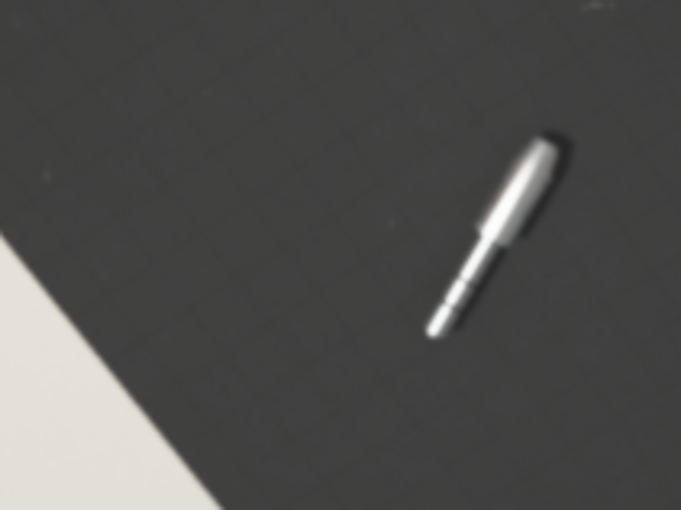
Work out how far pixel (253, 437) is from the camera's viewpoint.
30.7 cm
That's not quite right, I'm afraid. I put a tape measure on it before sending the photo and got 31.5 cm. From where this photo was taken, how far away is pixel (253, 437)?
31.5 cm
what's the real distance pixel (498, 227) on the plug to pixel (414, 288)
3.1 cm
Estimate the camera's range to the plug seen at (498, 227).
28 cm
